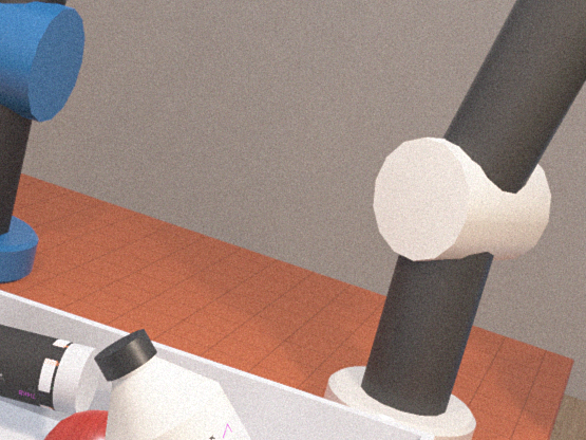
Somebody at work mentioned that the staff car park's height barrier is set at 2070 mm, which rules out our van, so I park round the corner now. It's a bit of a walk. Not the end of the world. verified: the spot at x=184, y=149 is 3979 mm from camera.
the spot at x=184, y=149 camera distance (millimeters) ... 3979
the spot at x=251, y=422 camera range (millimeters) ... 831
